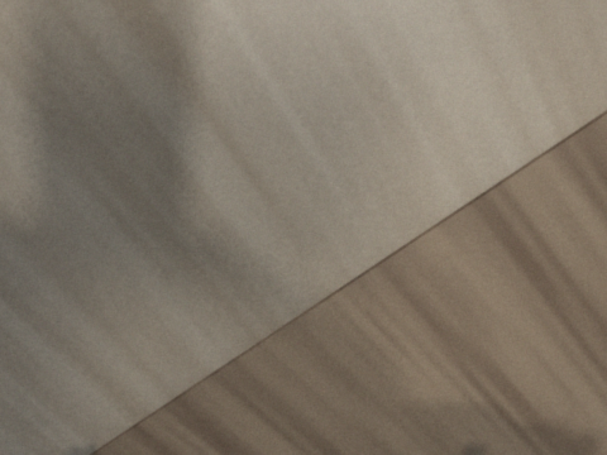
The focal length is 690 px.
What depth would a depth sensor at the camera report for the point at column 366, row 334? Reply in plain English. Roughly 98 mm from the viewpoint.
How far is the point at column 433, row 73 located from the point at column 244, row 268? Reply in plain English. Roughly 35 mm in a straight line.
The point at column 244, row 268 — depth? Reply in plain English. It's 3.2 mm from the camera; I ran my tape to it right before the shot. It looks closer to 92 mm, so I'd double-check that 3.2 mm.
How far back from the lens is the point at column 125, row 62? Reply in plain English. Roughly 78 mm.
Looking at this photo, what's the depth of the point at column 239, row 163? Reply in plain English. Roughly 84 mm from the viewpoint.
